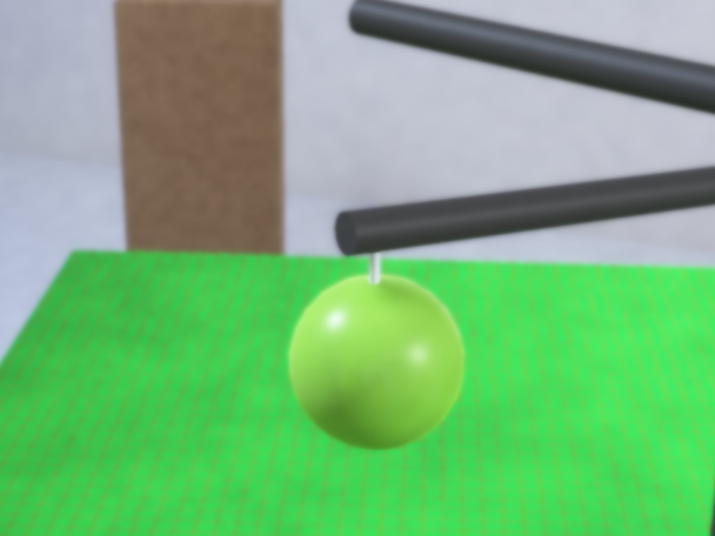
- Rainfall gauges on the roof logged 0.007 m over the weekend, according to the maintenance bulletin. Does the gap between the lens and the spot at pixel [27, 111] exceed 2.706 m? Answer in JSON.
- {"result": true}
